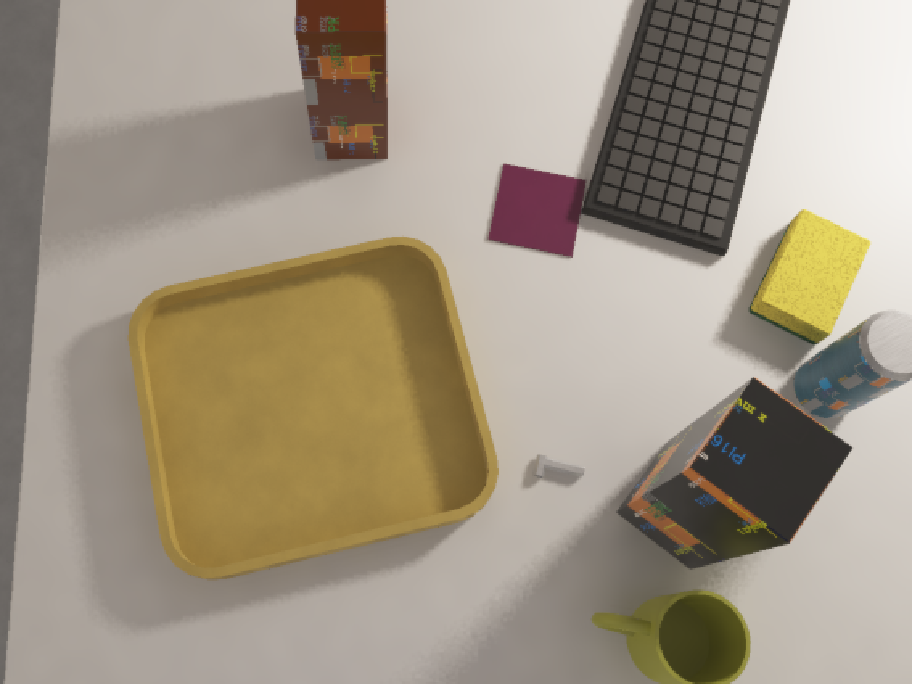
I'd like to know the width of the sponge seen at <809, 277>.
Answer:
6.7 centimeters.
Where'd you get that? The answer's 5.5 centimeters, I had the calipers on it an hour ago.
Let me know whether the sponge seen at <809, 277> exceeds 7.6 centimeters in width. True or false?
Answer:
False.
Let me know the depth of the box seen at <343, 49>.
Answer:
61.2 centimeters.
